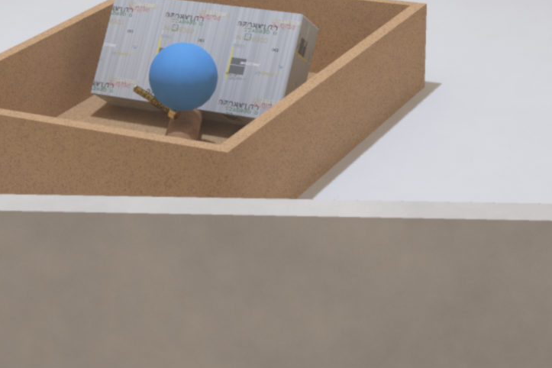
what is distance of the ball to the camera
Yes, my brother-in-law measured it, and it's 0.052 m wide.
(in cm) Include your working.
Real span = 5.2 cm (from the question)
Opposite edges: (149, 76), (217, 76)
Span in pixels = 217 − 149 = 68 px
Focal length ≈ 1560 px
Distance from the camera = focal length × real span / span in pixels = 1560 × 5.2 / 68 = 119.3 cm
